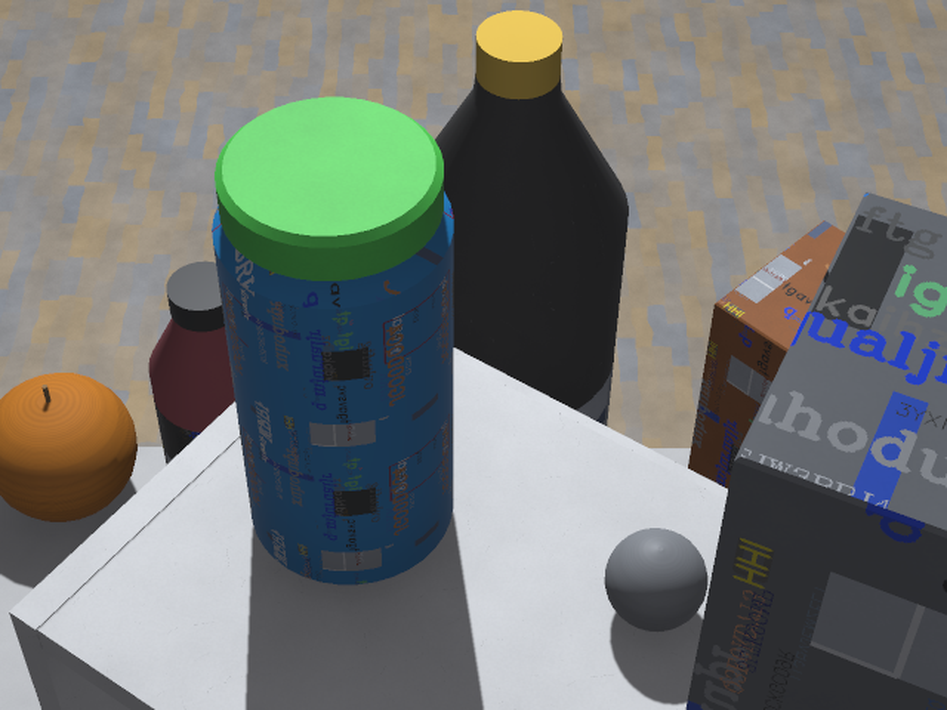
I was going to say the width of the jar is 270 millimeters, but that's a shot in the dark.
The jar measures 60 millimeters across.
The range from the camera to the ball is 469 millimeters.
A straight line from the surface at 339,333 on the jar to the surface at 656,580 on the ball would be 122 millimeters long.
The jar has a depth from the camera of 415 millimeters.
